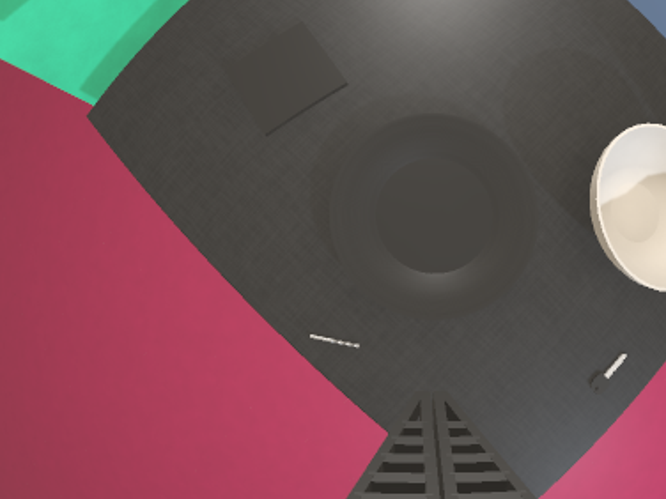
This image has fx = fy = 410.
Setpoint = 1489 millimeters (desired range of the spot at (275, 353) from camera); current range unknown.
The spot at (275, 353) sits 1259 millimeters from the camera.
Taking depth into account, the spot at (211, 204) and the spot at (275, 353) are 931 millimeters apart.
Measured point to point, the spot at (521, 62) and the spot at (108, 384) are 1625 millimeters apart.
